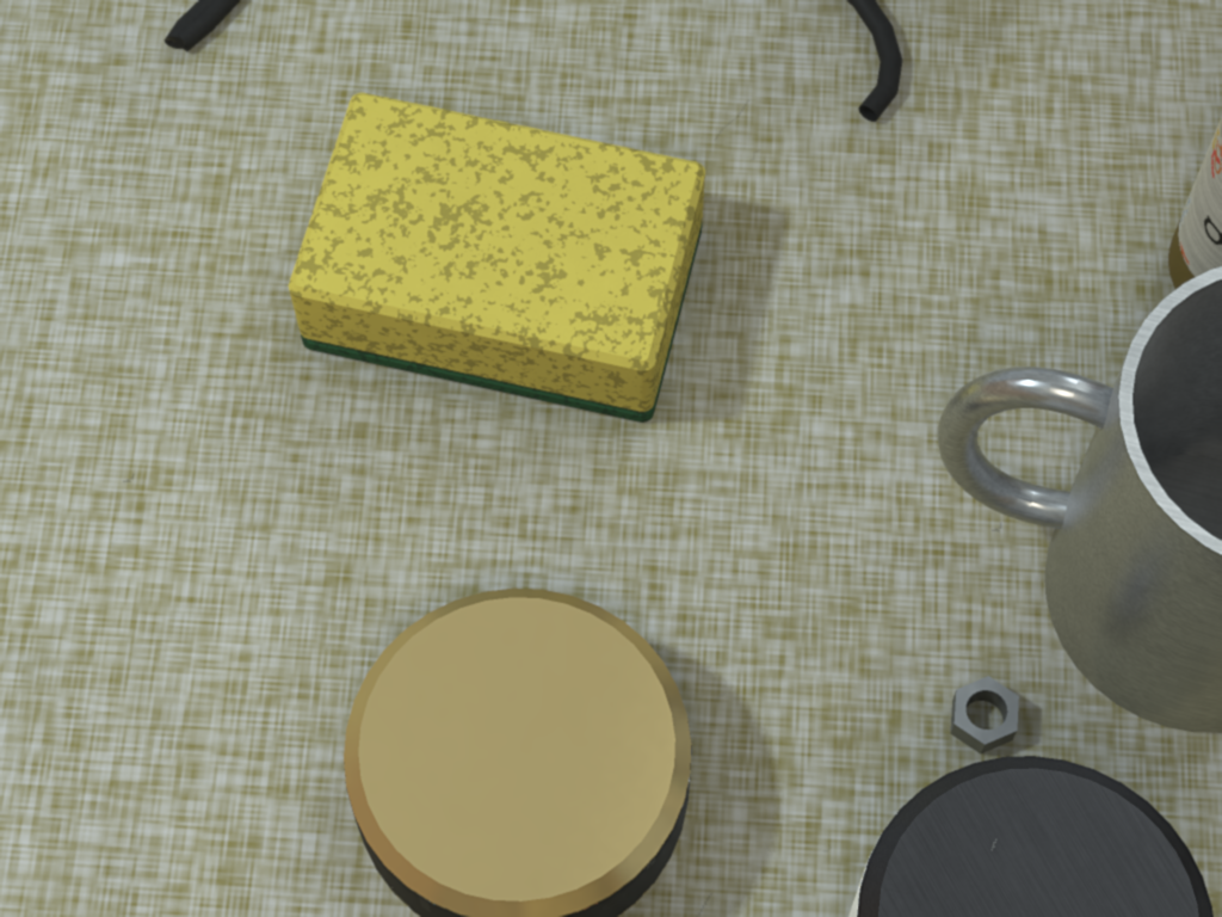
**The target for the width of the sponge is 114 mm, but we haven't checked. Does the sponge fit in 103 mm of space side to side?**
Yes

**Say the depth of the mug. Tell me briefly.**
About 577 mm.

